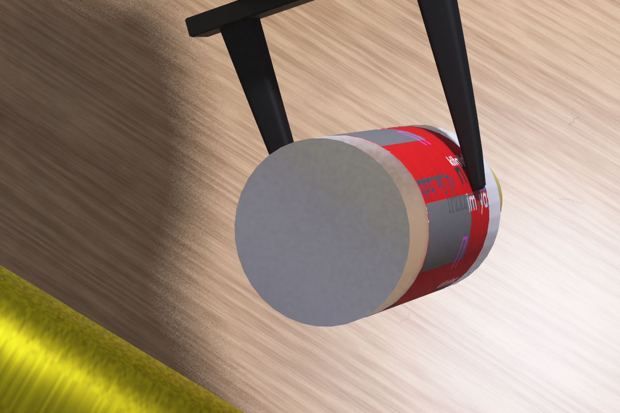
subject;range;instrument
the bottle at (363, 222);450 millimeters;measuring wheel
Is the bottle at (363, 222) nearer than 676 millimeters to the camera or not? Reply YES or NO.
YES
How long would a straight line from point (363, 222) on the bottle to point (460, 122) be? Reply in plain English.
The 3D distance between point (363, 222) on the bottle and point (460, 122) comes to 52 millimeters.
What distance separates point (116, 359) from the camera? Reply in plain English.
Seen from the camera, point (116, 359) lies at a depth of 301 millimeters.
